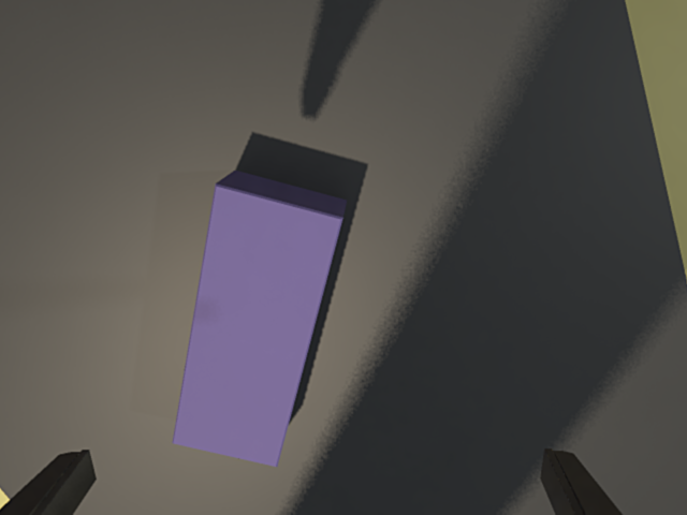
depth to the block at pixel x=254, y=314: 0.173 m
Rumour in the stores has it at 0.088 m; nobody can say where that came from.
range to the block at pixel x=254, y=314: 0.173 m
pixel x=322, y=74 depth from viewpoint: 0.167 m
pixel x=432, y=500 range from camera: 0.228 m
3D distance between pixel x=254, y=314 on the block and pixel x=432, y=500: 0.128 m
